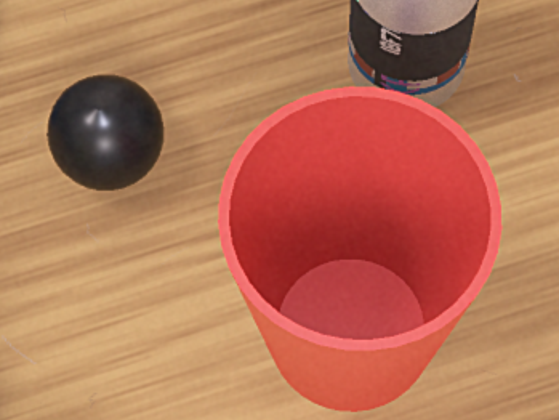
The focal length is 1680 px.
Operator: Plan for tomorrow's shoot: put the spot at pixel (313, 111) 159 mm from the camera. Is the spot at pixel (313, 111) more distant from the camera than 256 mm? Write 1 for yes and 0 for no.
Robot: 1
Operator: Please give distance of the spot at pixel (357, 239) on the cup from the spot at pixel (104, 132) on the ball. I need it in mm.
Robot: 91
